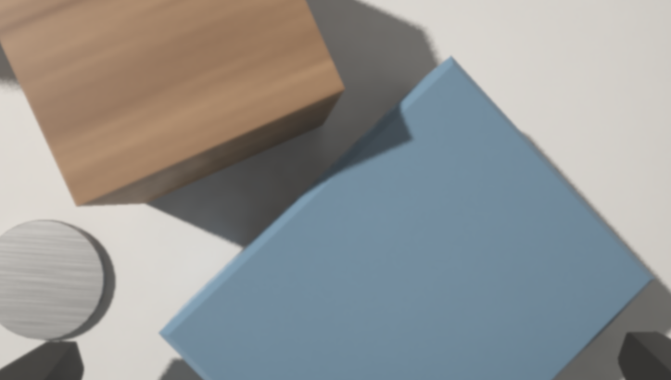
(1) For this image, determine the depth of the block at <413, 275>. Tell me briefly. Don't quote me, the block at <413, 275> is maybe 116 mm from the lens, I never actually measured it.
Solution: The depth is 93 mm.
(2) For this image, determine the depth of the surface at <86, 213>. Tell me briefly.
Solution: It's roughly 113 mm from the lens.
